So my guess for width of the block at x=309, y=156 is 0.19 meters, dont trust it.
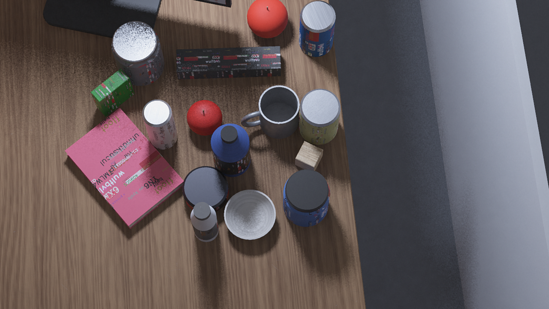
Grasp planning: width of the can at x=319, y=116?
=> 0.07 meters
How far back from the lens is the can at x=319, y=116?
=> 2.07 meters
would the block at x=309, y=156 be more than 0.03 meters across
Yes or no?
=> Yes
